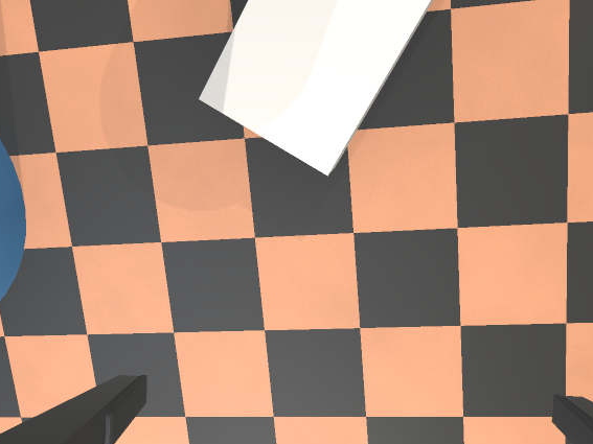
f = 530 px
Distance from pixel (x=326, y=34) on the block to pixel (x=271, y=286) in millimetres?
about 94 mm
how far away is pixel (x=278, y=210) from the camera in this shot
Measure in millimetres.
about 196 mm
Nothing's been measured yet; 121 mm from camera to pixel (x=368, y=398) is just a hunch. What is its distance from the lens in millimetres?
about 206 mm
